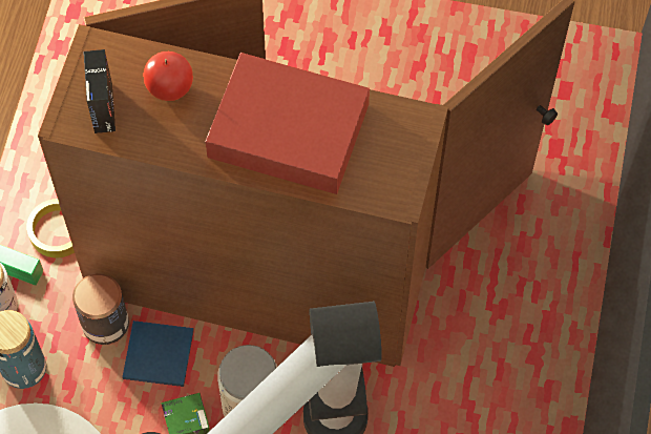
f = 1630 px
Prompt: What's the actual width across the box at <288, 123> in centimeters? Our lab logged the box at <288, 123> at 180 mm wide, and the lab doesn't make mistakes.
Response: 18cm

